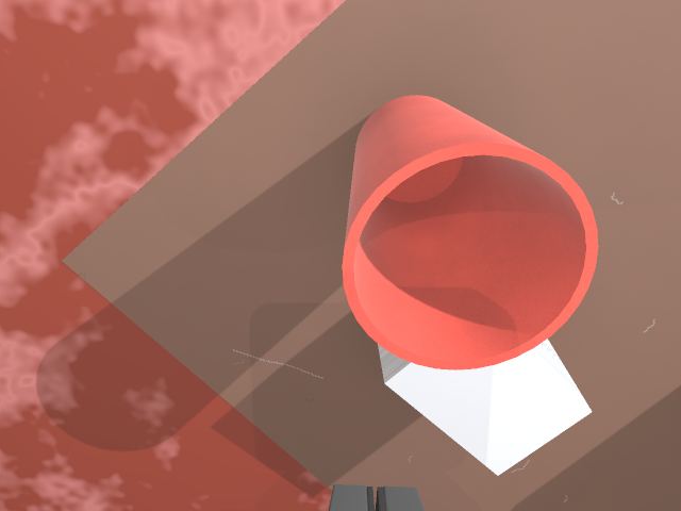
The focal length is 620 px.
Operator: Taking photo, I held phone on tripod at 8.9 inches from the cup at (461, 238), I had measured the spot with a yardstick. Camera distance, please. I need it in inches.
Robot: 8.9 inches
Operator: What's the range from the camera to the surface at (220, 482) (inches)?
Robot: 13 inches
